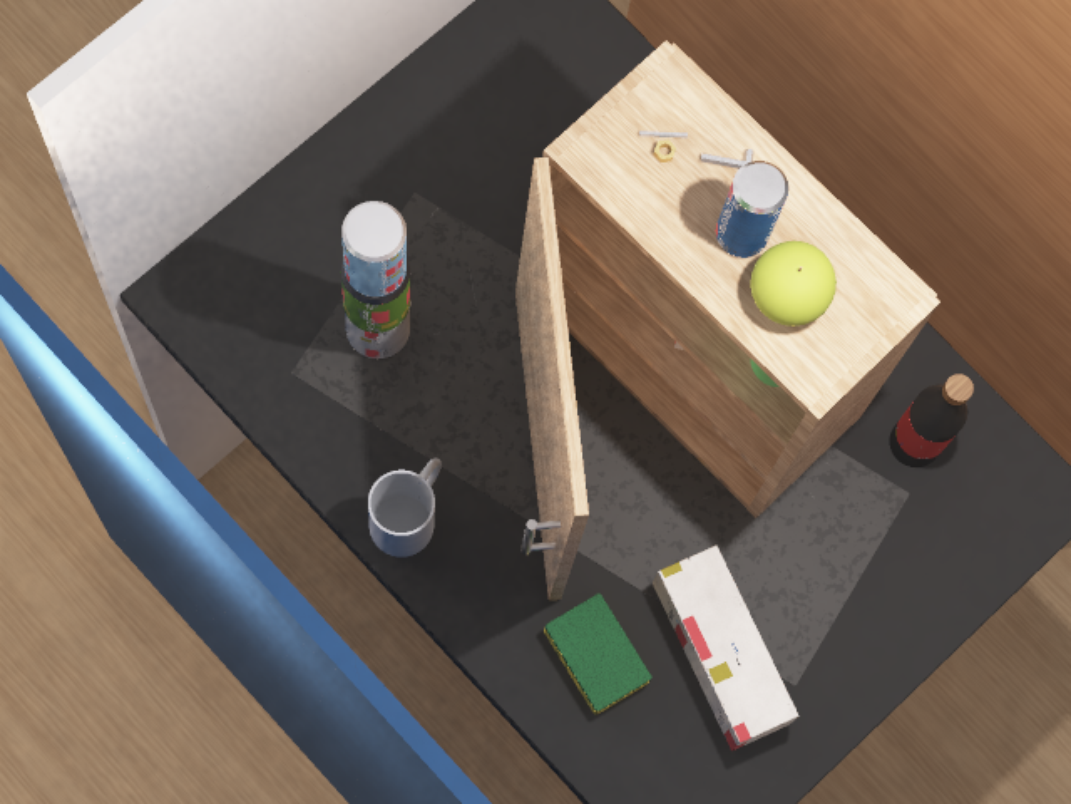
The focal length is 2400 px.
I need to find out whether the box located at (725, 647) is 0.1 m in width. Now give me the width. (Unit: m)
0.08 m or so.
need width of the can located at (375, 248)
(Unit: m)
Around 0.06 m, I'd say.
